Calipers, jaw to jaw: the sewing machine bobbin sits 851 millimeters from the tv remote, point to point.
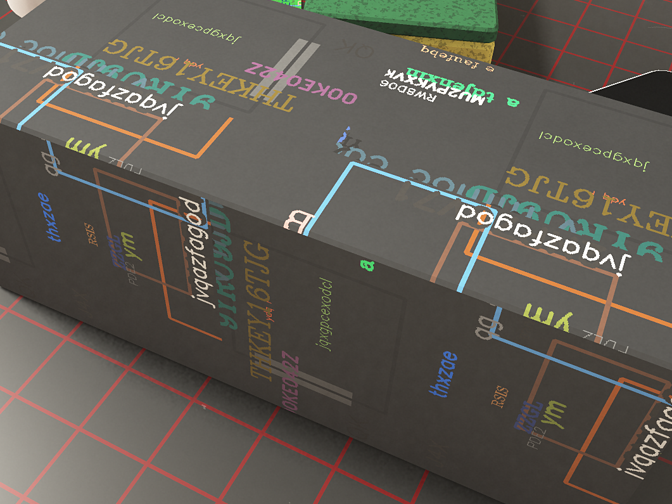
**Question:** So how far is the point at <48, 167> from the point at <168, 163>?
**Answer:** approximately 31 millimeters

